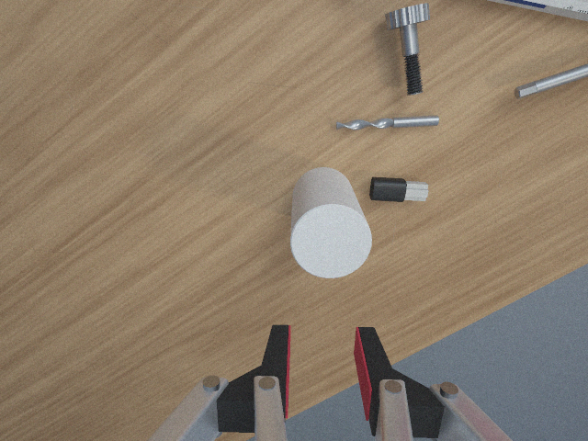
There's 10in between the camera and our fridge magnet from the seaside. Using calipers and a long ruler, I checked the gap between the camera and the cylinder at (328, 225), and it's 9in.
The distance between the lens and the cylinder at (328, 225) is 9in.
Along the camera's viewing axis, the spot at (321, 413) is 58in out.
